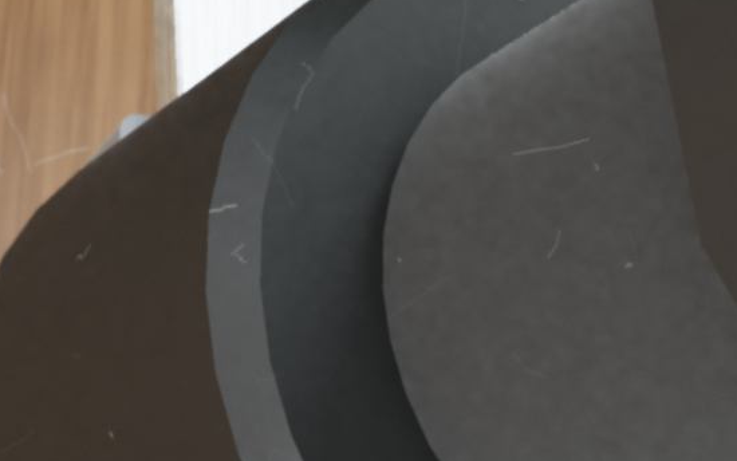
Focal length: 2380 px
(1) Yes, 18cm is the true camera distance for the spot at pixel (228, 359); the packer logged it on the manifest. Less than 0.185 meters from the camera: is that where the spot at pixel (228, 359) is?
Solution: yep
